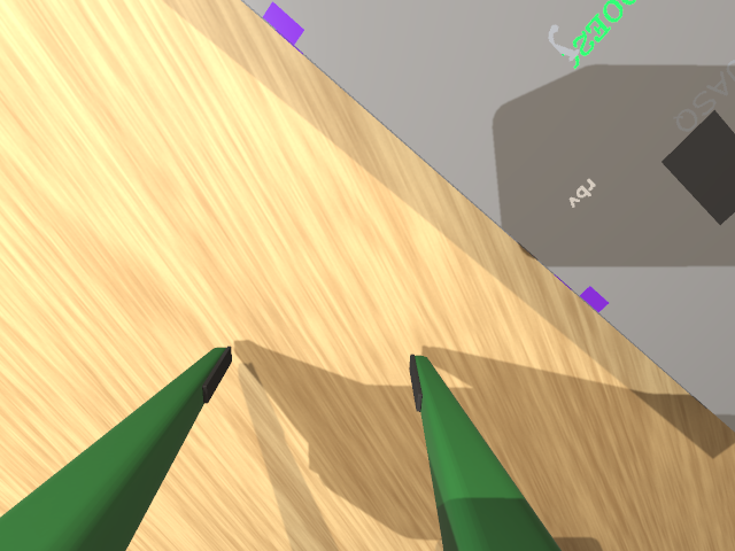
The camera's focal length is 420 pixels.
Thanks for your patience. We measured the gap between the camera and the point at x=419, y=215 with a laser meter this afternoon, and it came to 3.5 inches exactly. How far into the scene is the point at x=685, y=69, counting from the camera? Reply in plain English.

2.7 inches.

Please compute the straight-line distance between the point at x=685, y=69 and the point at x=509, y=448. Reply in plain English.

It comes to 3.6 inches.

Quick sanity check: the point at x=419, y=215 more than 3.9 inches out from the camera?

no

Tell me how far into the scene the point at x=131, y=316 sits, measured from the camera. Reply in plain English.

That's 3.8 inches.

